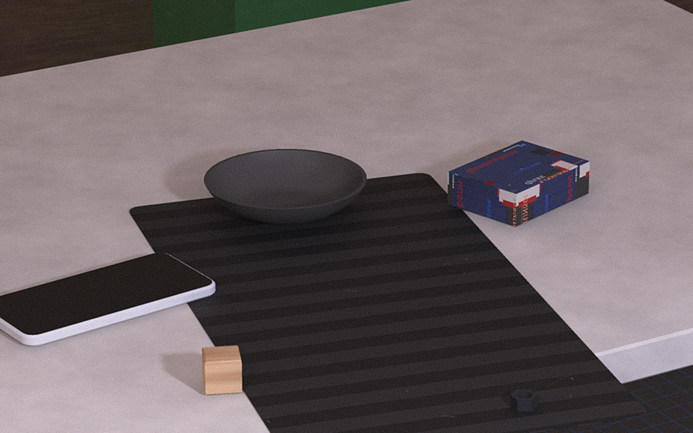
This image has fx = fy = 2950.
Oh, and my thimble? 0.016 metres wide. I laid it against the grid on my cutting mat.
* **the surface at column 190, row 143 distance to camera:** 2.37 metres
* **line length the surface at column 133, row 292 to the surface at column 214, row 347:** 0.14 metres
